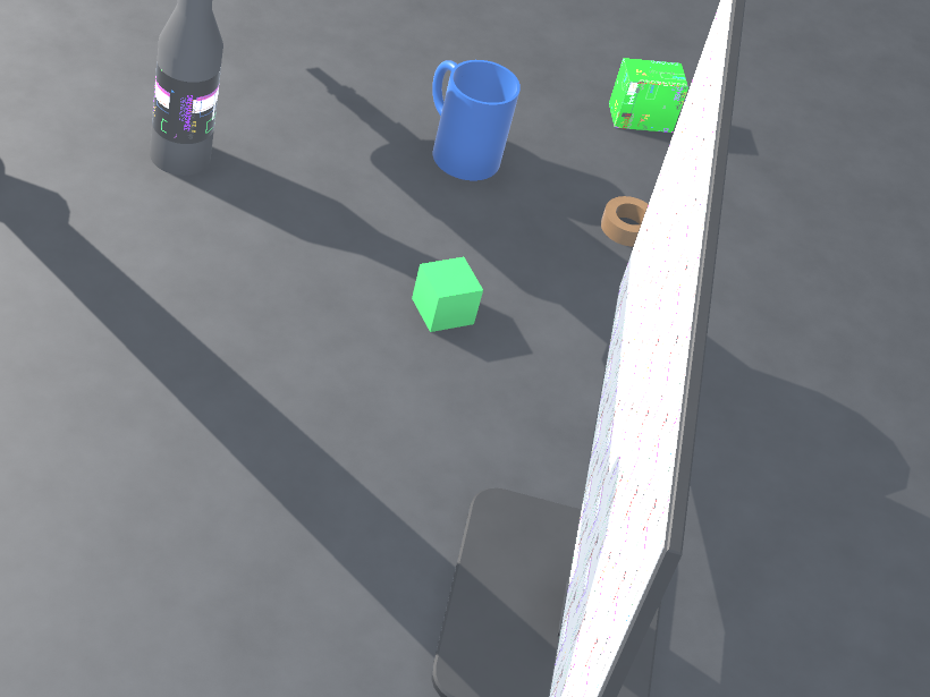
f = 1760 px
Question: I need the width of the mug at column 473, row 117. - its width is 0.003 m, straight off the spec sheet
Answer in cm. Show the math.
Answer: 0.003 m can't be right, so I'll go by the picture.
Distance ≈ 174.1 cm
Opposite edges: (440, 120), (512, 120)
Apparent size = 512 − 440 = 72 px
Physical size = distance × apparent size / focal length = 174.1 × 72 / 1760 = 7.1 cm
